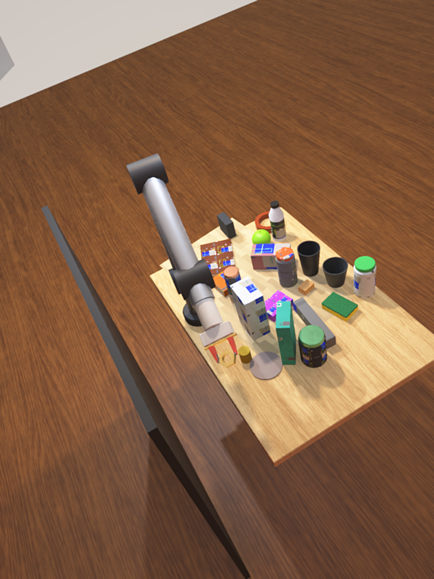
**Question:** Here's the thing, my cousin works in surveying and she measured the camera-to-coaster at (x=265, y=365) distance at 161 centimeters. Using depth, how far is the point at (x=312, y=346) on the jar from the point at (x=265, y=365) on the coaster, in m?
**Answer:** It comes to 0.2 meters.

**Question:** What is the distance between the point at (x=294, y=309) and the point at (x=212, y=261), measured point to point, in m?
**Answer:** It comes to 0.43 meters.

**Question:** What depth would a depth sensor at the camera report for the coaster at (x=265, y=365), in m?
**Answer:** It's 1.61 meters away.

